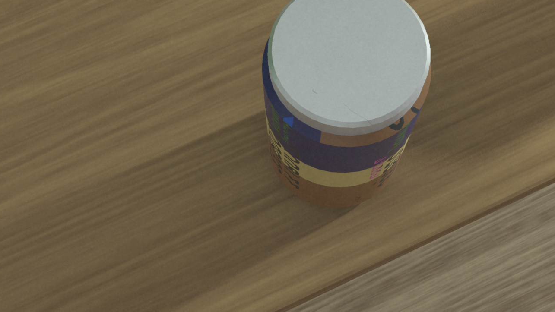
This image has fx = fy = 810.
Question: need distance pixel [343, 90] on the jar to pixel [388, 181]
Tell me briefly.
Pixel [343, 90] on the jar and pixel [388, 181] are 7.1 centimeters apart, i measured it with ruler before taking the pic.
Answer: 7.1 centimeters

